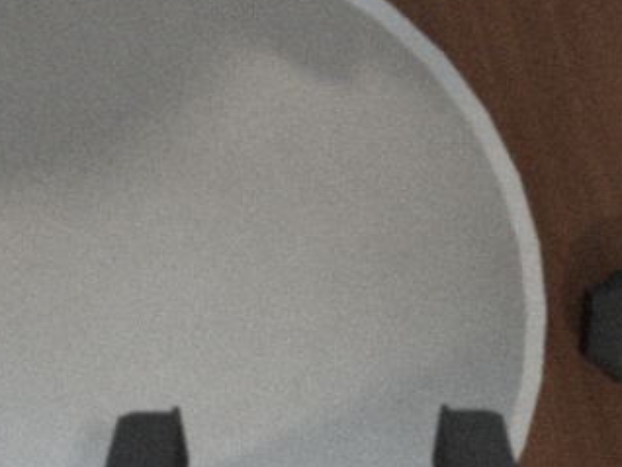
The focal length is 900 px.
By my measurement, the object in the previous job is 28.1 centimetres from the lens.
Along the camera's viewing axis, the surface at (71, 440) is 17.7 centimetres out.
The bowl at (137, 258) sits 17.4 centimetres from the camera.
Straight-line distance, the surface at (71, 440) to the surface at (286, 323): 4.9 centimetres.
